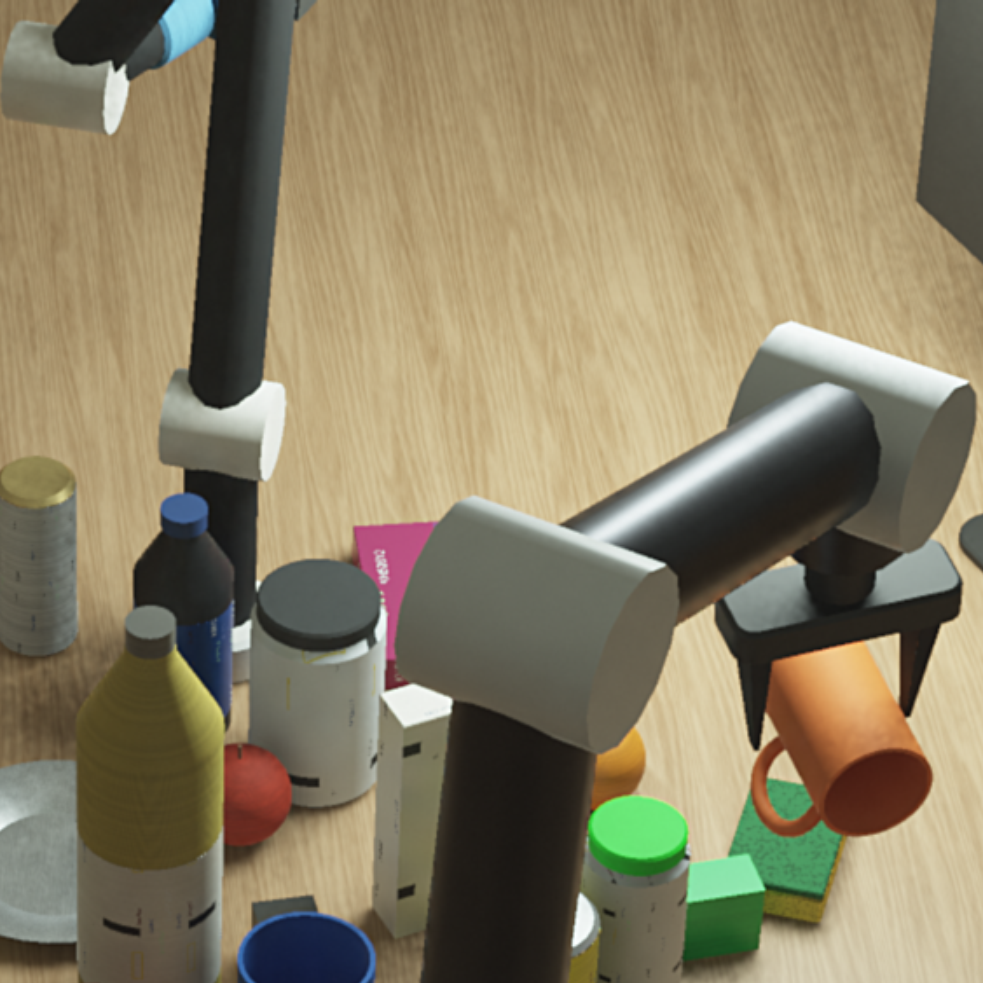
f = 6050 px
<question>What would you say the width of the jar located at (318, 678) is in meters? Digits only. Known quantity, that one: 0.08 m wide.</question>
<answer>0.08</answer>
